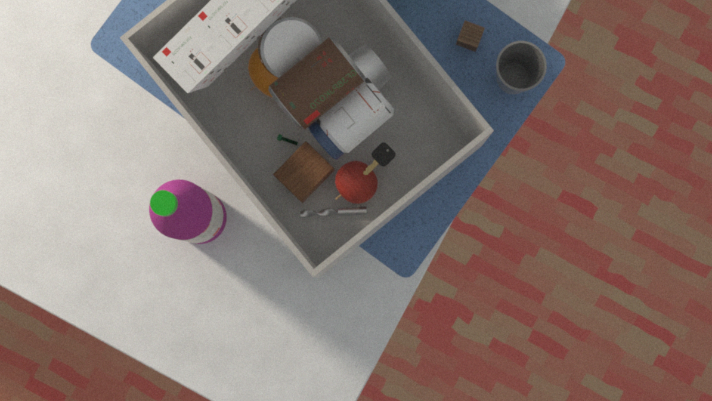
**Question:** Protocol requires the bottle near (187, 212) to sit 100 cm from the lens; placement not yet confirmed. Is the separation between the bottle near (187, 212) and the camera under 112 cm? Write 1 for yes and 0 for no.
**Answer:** 0

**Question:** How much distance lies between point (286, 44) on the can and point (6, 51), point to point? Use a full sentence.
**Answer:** The straight-line distance between point (286, 44) on the can and point (6, 51) is 43 cm.

